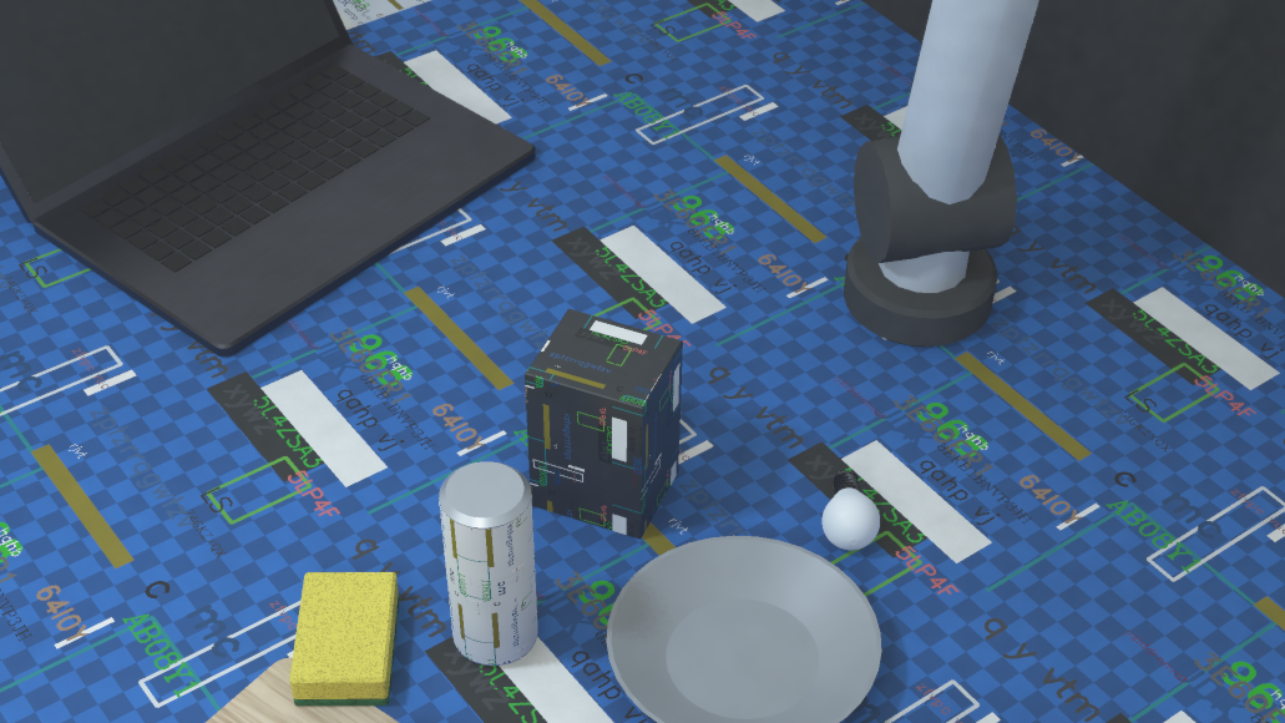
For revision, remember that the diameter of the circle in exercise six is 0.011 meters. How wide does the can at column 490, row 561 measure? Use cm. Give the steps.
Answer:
Depth ~ 110.0 cm
Opposite edges: (447, 567), (534, 559)
Size in pixels = sqrt((534 - 447)**2 + (567 - 559)**2) = 87 px
Focal length ~ 1870 px
Real size = depth * size in pixels / focal length = 110.0 * 87 / 1870 = 5.1 cm
